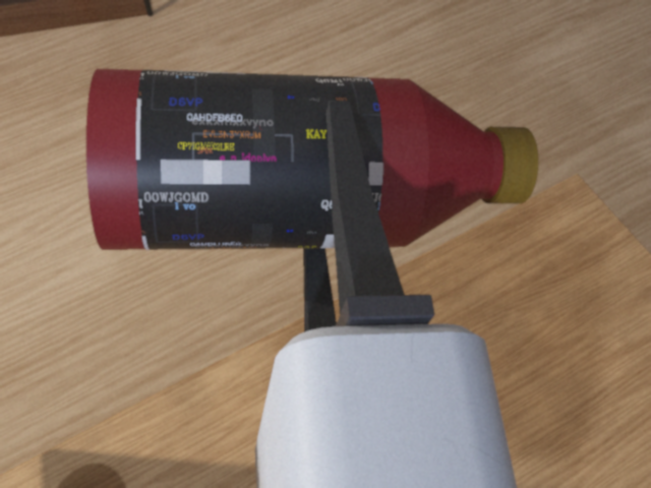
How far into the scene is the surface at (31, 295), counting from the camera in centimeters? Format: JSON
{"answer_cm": 144.4}

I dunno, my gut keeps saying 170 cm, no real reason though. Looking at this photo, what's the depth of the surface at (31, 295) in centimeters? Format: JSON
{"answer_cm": 144.4}

